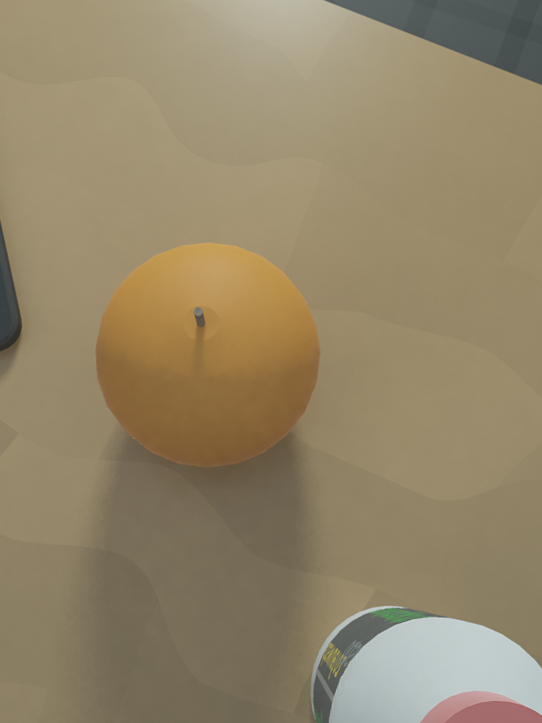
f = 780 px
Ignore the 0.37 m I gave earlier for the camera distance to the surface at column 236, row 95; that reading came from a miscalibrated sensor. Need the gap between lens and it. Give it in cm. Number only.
31.8
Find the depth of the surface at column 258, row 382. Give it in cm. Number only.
22.4
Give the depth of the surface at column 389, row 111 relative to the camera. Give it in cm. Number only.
31.7
